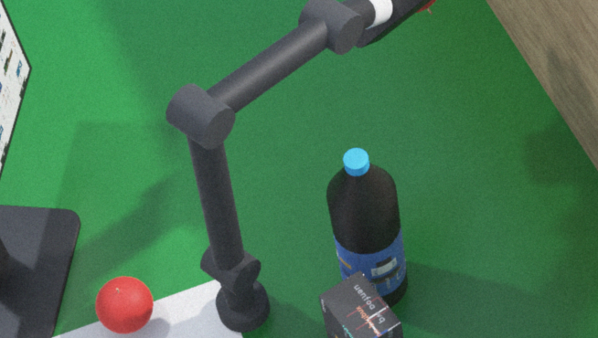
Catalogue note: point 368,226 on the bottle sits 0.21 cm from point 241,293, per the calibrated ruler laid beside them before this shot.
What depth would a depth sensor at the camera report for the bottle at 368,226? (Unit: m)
1.99 m
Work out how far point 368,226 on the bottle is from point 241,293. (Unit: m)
Roughly 0.21 m. The 0.21 cm figure must have the wrong number or unit.
